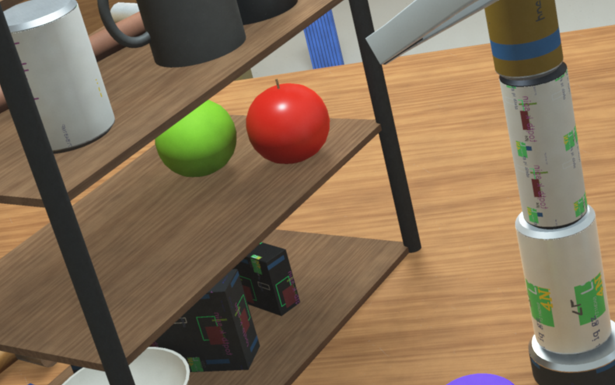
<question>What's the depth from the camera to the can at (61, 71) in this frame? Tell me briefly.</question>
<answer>940 millimetres, roughly.</answer>
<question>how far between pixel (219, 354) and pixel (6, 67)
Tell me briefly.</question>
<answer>Somewhere around 439 millimetres.</answer>
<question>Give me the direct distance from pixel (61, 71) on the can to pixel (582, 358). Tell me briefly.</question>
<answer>Approximately 492 millimetres.</answer>
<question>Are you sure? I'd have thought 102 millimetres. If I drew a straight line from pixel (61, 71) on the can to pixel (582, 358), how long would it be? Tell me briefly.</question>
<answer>Just about 492 millimetres.</answer>
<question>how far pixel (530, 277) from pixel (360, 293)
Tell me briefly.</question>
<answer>Looks like 279 millimetres.</answer>
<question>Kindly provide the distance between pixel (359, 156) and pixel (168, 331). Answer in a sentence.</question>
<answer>The distance is about 483 millimetres.</answer>
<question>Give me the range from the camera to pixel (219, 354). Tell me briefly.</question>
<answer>Approximately 1176 millimetres.</answer>
